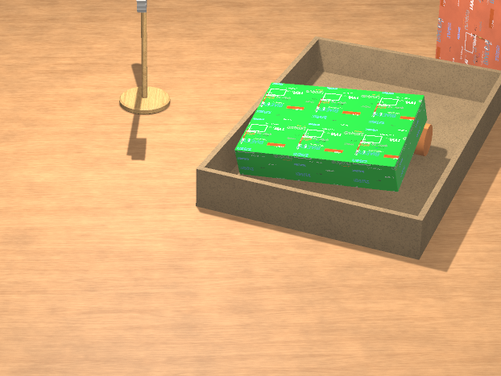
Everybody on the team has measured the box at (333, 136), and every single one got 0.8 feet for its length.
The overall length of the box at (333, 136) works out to 0.8 feet.
